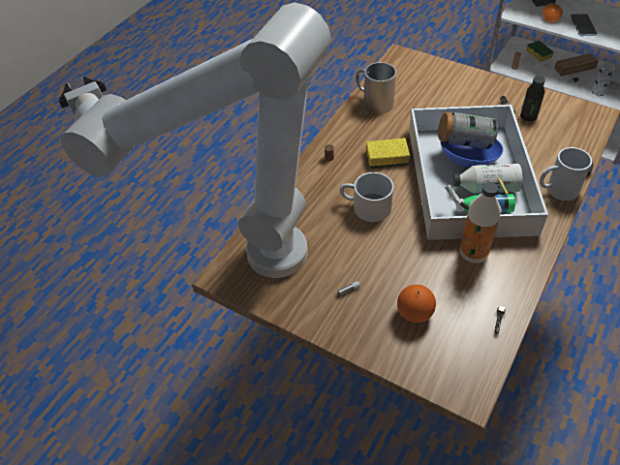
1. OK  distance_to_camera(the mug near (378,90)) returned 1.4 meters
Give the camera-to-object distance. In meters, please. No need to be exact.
1.4 meters.
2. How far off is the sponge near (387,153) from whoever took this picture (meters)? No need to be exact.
Around 1.3 meters.
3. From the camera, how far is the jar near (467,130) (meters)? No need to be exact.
Around 1.3 meters.
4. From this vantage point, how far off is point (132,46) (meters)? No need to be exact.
Around 2.8 meters.
